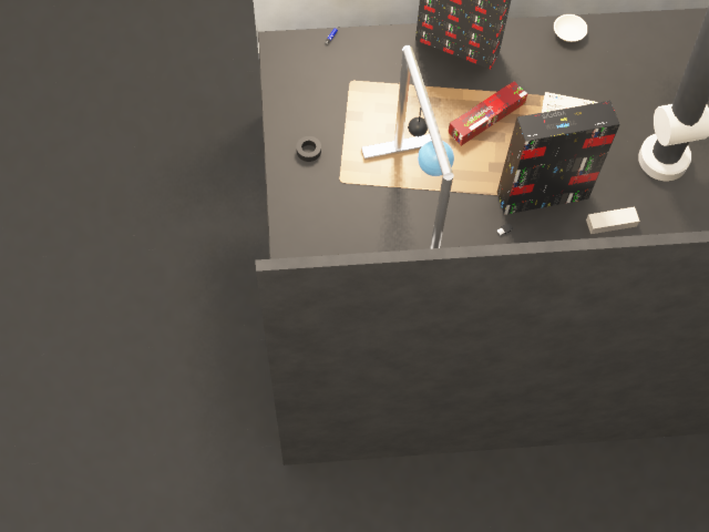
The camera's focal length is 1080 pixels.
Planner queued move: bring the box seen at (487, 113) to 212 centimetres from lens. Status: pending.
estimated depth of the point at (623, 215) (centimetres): 231
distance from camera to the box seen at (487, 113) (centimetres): 240
